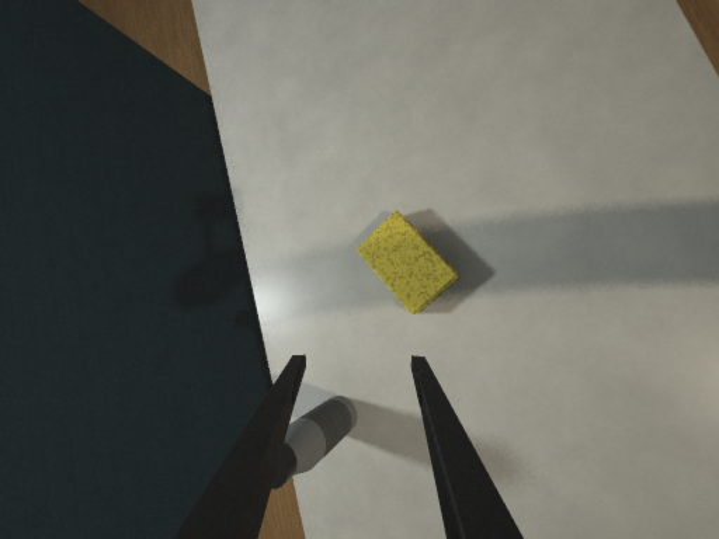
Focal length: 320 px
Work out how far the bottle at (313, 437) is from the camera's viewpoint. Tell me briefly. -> Roughly 283 mm from the viewpoint.
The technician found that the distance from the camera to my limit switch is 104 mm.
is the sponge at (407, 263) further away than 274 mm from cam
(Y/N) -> Y
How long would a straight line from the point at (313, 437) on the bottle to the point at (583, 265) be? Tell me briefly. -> About 286 mm, straight-line.
